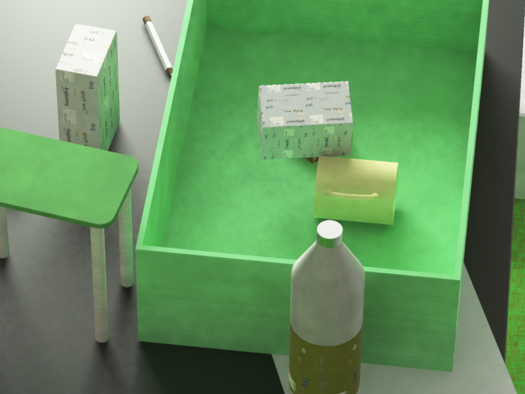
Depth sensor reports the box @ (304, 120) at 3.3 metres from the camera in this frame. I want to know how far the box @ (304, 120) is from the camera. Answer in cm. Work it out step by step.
Depth ≈ 330.0 cm (as stated)
Answer: 330.0 cm
